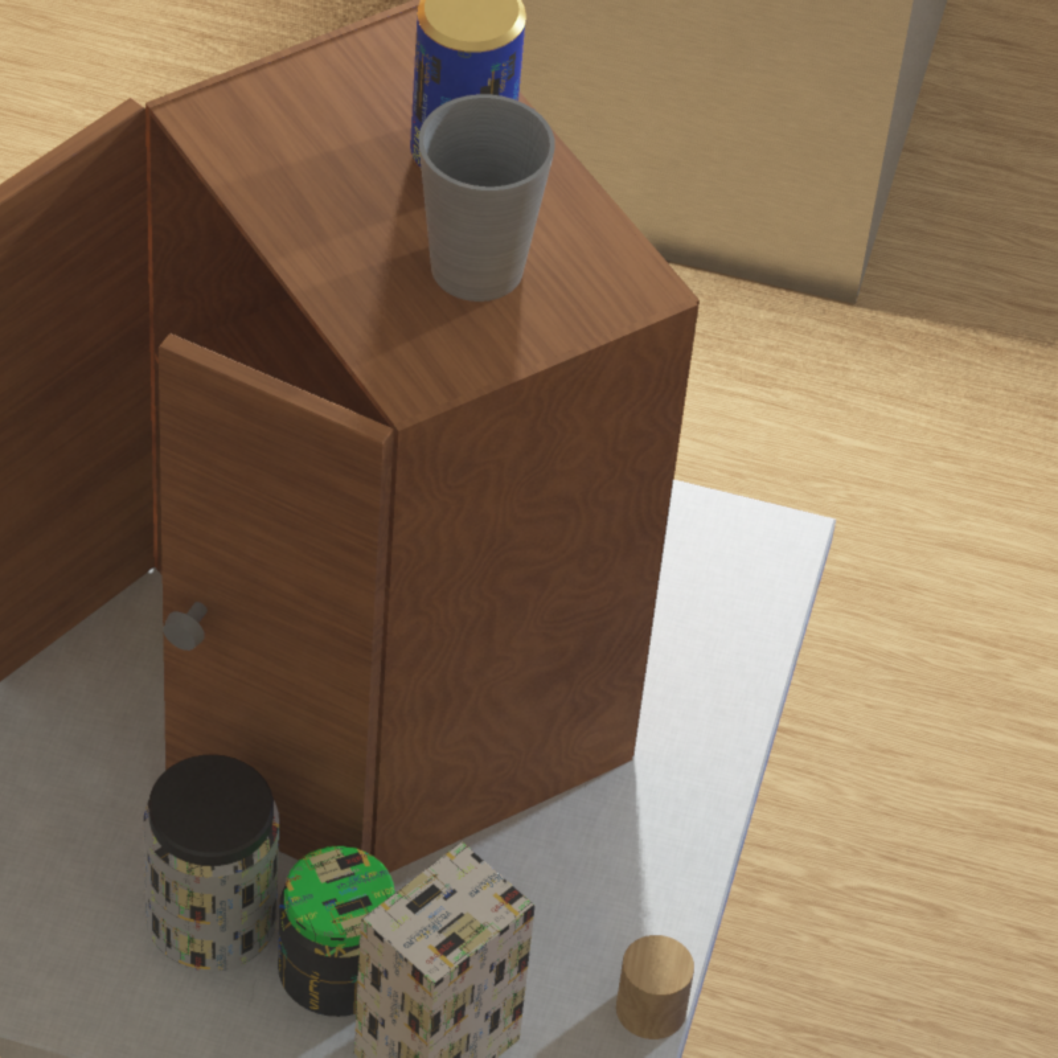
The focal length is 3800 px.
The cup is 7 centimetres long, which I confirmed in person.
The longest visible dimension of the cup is 7 centimetres.
